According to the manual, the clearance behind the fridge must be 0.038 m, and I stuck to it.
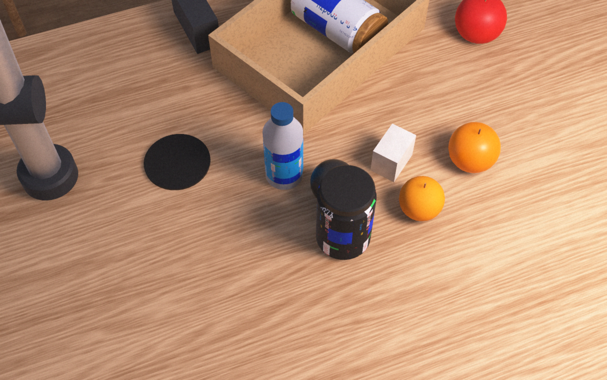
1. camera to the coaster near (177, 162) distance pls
~1.188 m
